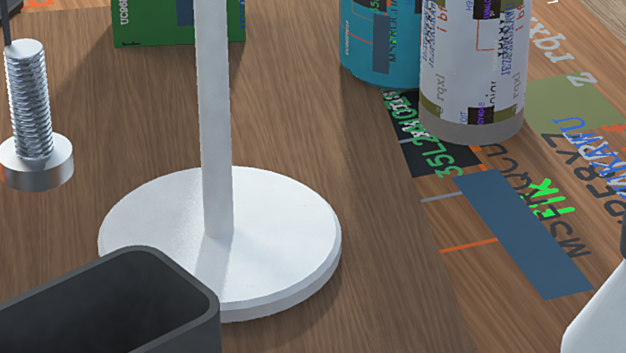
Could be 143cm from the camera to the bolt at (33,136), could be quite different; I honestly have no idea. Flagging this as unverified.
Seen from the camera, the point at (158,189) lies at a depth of 99cm.
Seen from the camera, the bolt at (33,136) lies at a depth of 85cm.
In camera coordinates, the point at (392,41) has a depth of 108cm.
